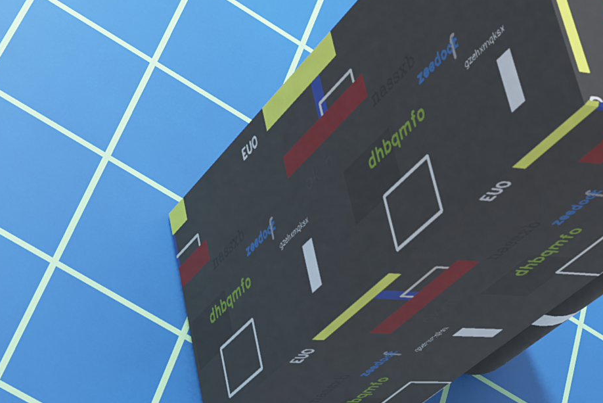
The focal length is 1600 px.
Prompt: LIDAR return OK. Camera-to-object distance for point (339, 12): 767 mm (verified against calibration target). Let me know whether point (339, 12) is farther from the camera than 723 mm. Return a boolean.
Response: True

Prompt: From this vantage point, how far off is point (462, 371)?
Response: 614 mm

